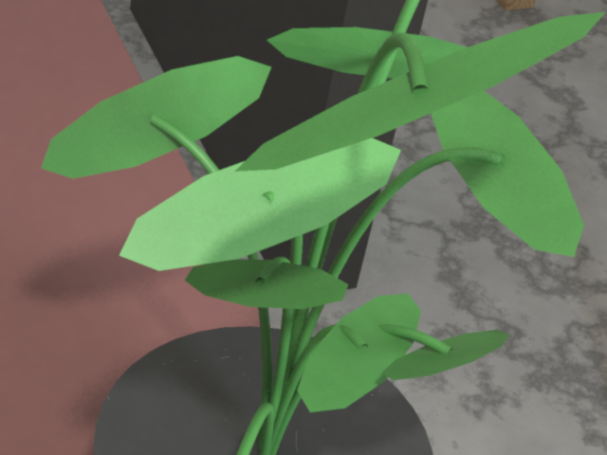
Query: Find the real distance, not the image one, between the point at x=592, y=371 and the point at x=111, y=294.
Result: Close to 0.99 meters.
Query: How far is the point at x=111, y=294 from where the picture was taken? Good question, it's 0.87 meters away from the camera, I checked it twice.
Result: It's 0.87 meters, as stated.
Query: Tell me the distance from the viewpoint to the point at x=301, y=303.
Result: Depth: 0.47 meters.
